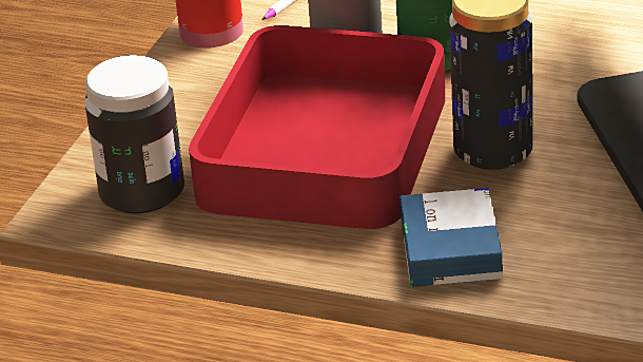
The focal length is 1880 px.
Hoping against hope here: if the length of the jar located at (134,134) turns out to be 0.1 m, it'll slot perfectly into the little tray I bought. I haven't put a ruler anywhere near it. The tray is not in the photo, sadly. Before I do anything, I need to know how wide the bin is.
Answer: About 0.19 m
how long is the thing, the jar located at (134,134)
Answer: About 0.13 m
